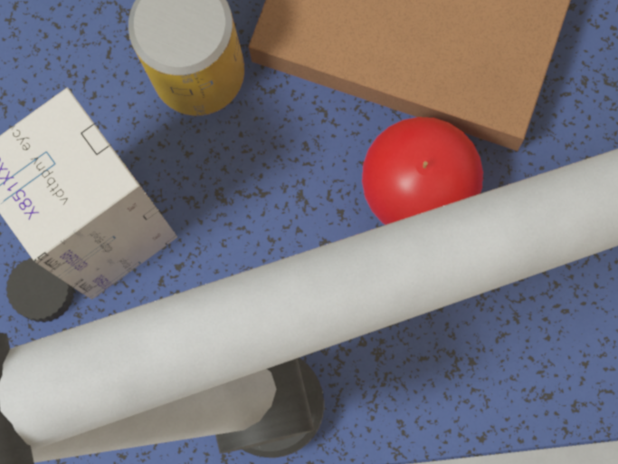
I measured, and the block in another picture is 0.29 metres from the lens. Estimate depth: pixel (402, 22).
1.055 metres
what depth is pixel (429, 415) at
1.054 metres
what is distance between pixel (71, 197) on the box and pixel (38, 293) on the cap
0.185 metres
